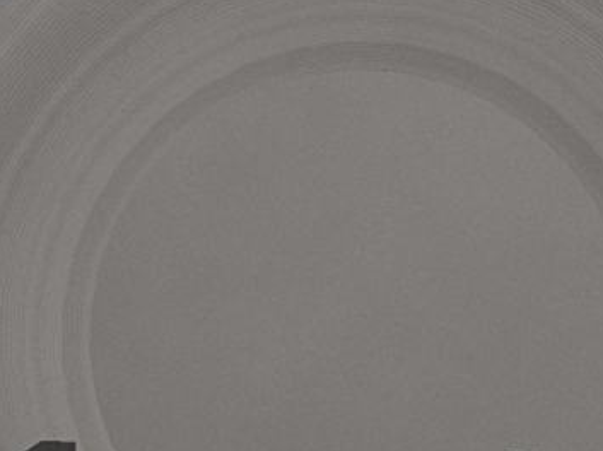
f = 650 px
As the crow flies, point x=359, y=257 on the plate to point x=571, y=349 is 6.4 cm.
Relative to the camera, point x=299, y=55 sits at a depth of 17.7 cm.
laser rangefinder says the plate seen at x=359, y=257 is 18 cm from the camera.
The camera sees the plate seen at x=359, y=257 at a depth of 18 cm.
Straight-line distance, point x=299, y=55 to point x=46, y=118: 6.9 cm.
